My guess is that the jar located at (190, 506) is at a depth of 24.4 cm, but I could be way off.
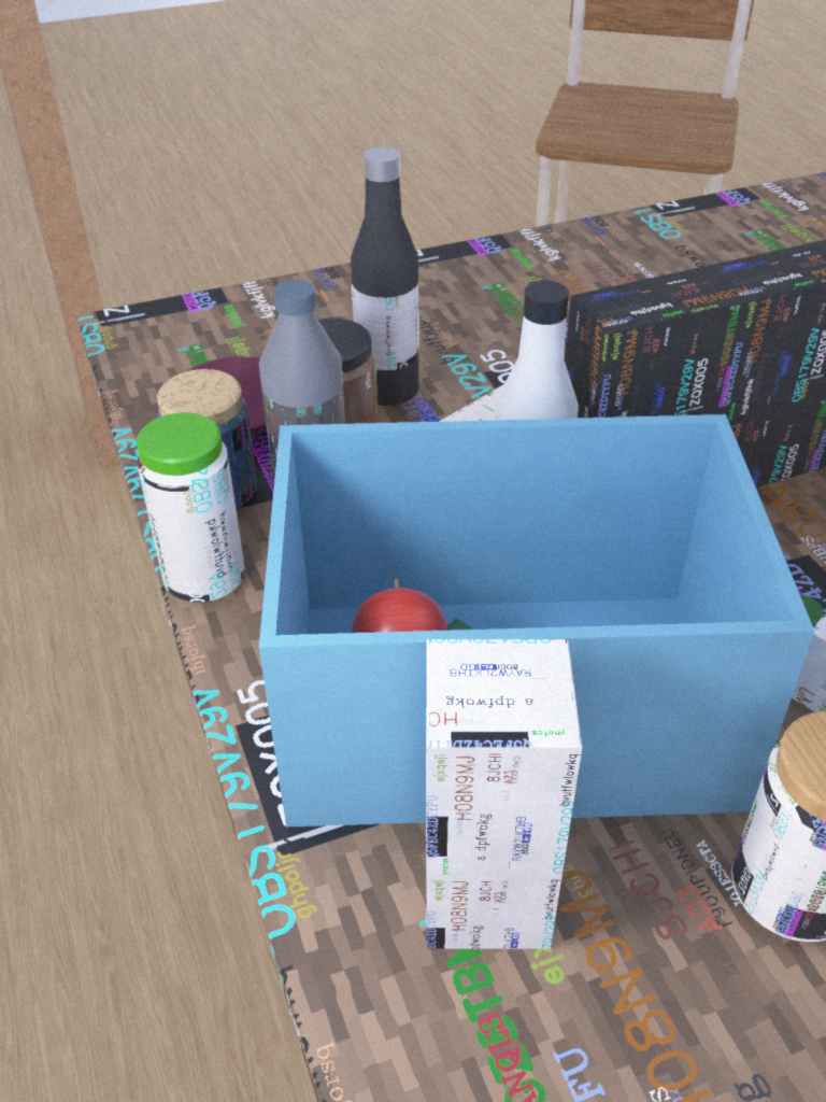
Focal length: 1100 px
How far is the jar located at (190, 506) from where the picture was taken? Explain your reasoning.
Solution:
True span ≈ 6.3 cm
Endpoints: (148, 515), (234, 498)
Apparent span = √((234 − 148)² + (515 − 498)²) = 88 px
Depth = focal length × true span ÷ apparent span = 1100 × 6.3 ÷ 88 = 78.8 cm
